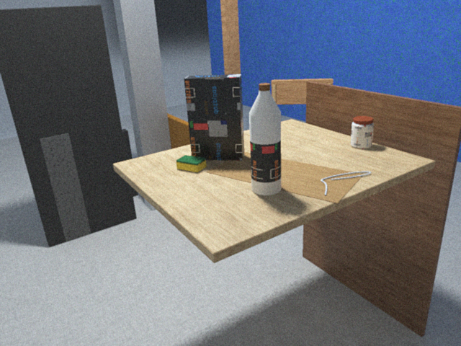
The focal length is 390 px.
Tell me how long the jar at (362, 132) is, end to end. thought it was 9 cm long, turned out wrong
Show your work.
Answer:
Distance from the camera ~ 142.8 cm
Endpoints: (361, 148), (363, 116)
Size in the image = sqrt((363 - 361)**2 + (148 - 116)**2) = 32 px
True size = distance from the camera * size in the image / focal length = 142.8 * 32 / 390 = 11.7 cm
